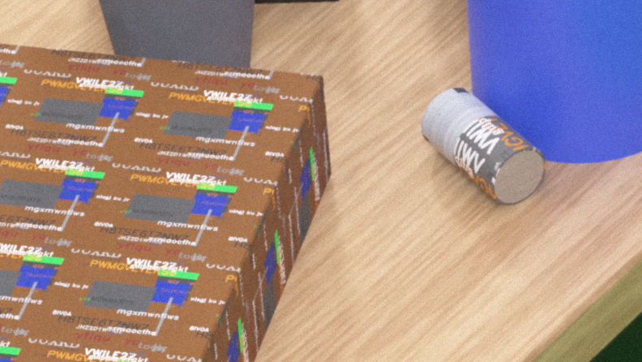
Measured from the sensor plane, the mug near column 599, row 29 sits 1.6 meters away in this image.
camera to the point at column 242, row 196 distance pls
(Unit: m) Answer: 1.6 meters.
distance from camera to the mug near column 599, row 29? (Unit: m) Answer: 1.6 meters.
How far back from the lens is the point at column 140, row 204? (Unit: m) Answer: 1.6 meters.
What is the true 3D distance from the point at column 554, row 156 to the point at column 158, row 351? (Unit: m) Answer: 0.2 meters.
